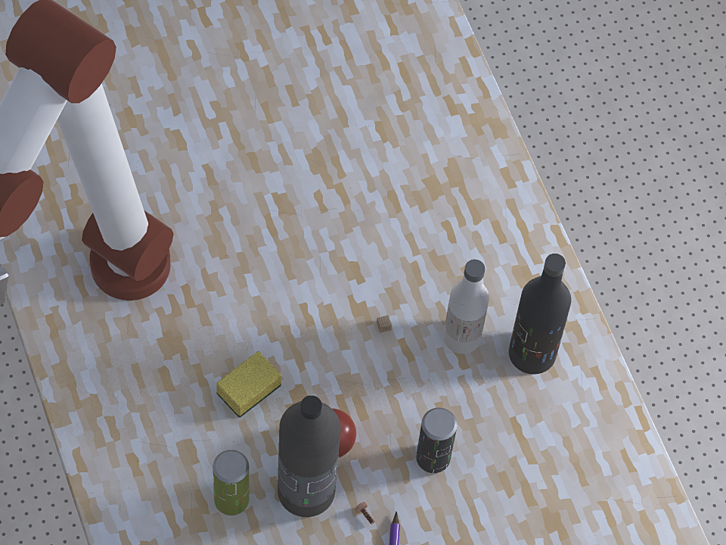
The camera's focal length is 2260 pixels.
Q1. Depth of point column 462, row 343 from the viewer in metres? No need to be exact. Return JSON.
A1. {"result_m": 3.5}

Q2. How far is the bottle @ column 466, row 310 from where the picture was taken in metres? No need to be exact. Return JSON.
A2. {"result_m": 3.4}

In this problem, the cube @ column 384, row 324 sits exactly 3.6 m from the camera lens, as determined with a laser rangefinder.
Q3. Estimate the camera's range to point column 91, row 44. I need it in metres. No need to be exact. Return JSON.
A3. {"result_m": 2.9}

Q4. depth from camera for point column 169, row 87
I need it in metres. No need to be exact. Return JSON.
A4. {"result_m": 3.8}

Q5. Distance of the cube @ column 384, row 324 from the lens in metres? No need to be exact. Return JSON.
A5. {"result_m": 3.6}

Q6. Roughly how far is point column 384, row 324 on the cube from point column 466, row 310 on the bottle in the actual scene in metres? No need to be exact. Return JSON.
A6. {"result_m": 0.2}

